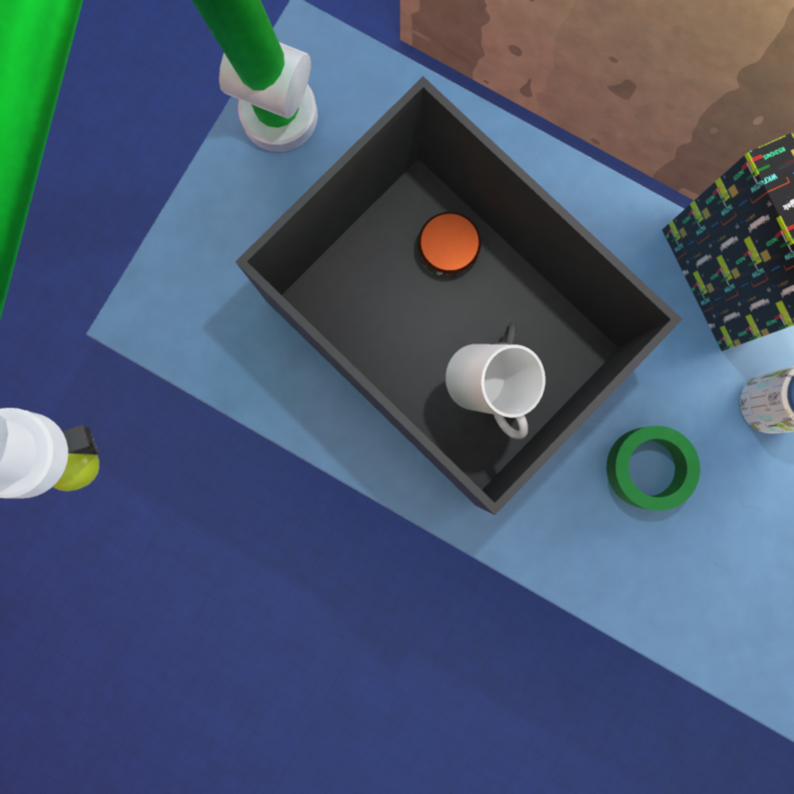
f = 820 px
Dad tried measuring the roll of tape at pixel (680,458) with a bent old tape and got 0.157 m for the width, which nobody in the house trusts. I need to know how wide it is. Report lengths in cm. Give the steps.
Depth ≈ 107.2 cm
Endpoints: (607, 468), (699, 468)
Size in the image = 699 − 607 = 92 px
Actual size = depth × size in the image / focal length = 107.2 × 92 / 820 = 12.0 cm
